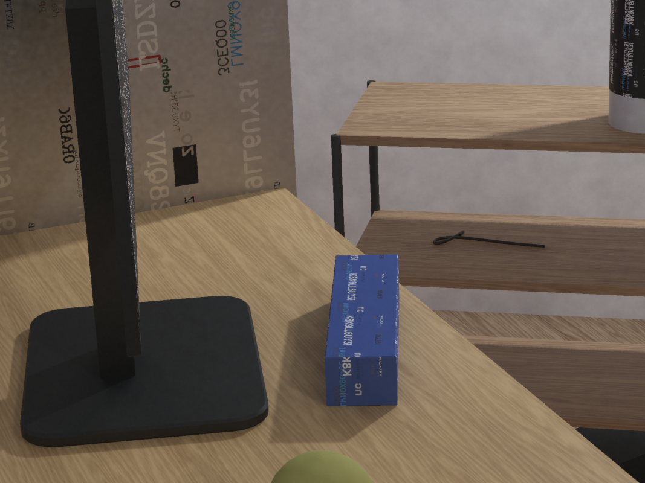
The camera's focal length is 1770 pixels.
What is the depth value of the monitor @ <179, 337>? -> 132.7 centimeters
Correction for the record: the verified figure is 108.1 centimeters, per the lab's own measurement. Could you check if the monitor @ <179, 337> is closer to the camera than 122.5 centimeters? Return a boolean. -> true
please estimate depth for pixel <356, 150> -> 290.6 centimeters
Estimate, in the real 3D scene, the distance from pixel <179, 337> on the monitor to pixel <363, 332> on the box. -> 12.6 centimeters
